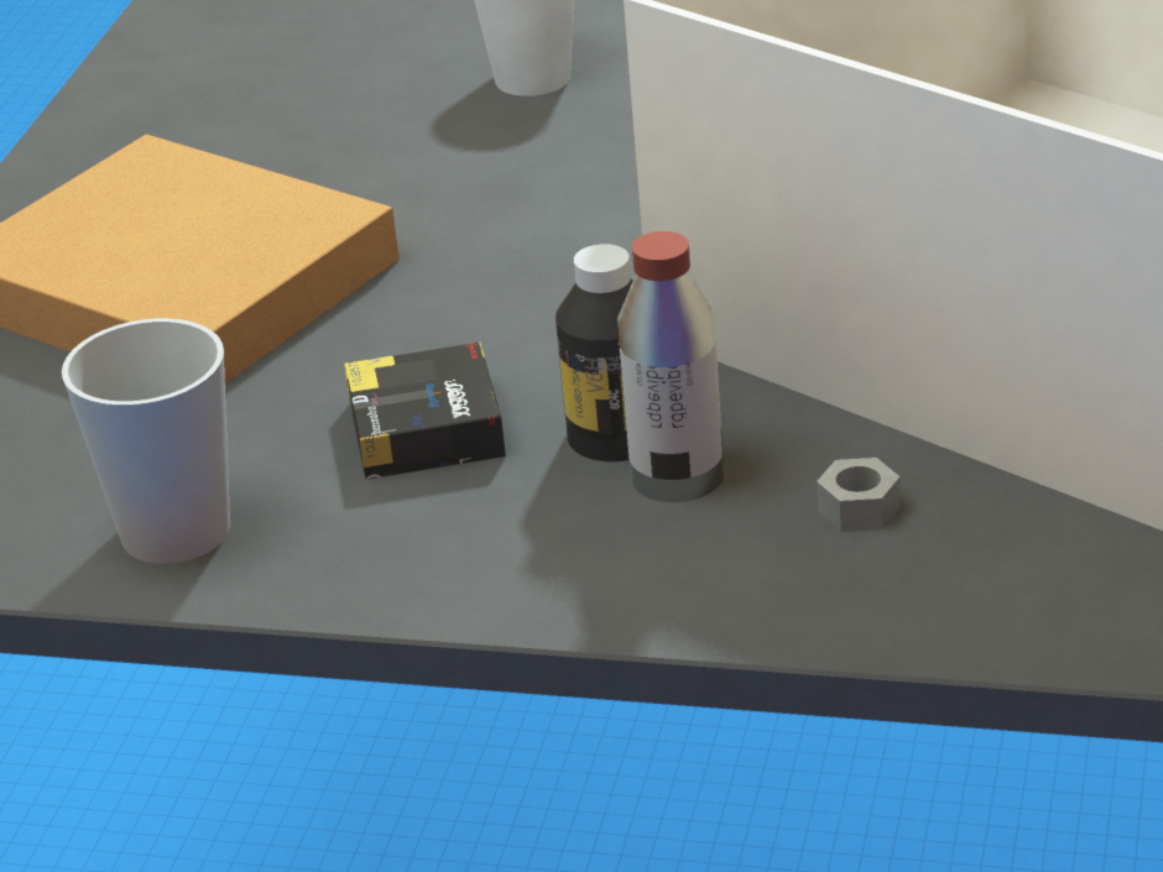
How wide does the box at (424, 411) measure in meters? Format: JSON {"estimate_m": 0.08}
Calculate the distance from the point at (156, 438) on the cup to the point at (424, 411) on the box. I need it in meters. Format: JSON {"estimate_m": 0.17}
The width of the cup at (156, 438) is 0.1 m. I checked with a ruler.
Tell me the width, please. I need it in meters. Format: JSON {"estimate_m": 0.1}
